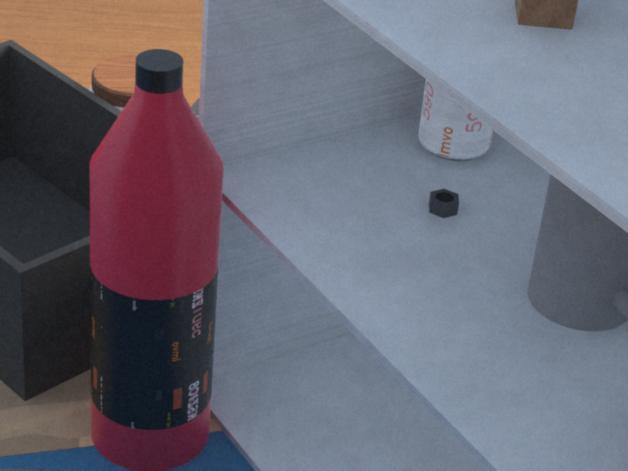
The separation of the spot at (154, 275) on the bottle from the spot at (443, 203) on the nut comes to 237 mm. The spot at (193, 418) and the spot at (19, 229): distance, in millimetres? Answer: 383 mm
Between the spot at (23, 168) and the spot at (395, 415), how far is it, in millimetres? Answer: 544 mm
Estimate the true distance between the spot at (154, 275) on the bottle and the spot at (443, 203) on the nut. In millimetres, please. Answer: I'll go with the given 237 mm.
